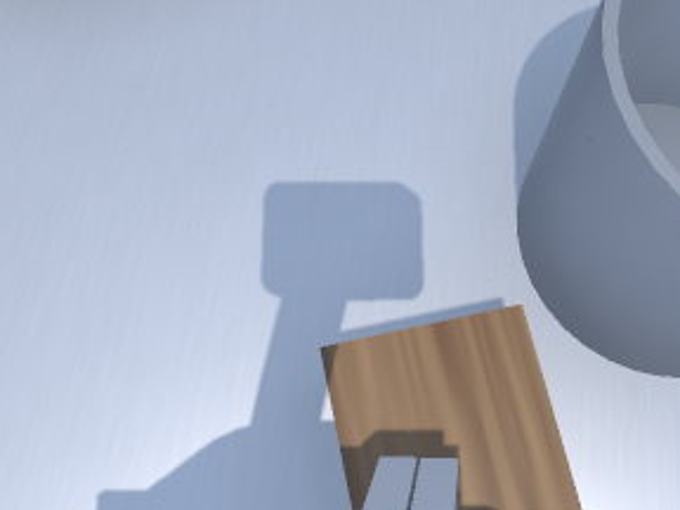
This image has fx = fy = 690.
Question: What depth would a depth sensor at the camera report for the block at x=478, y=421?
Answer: Approximately 15 cm.

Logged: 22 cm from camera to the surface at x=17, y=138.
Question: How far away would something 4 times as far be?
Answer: It works out to 88 cm.

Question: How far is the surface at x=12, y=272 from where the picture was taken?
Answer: 20 cm from the camera.

